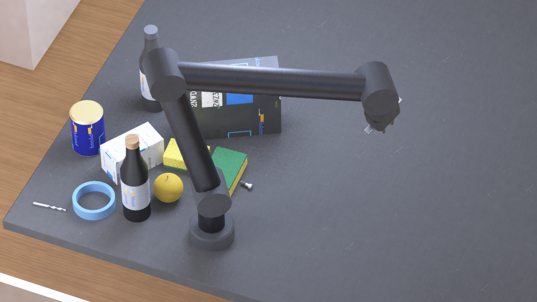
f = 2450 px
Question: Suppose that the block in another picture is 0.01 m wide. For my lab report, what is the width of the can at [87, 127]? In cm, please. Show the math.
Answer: Distance from the camera: about 532.0 cm
Endpoints: (71, 129), (104, 126)
Apparent size = sqrt((104 - 71)^2 + (129 - 126)^2) = 33 px
Real size = distance from the camera * apparent size / focal length = 532.0 * 33 / 2450 = 7.2 cm
